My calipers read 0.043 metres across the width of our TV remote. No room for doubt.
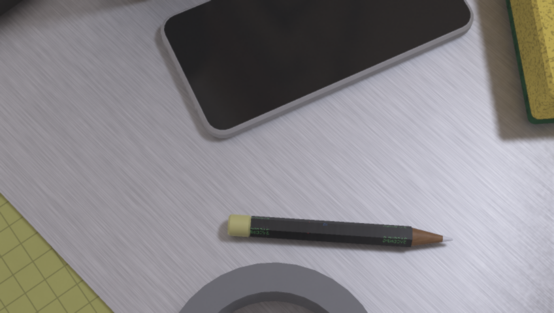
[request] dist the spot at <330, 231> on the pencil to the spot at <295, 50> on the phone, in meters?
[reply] 0.1 metres
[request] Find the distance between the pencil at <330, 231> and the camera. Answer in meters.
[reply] 0.425 metres
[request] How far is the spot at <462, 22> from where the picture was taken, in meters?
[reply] 0.467 metres
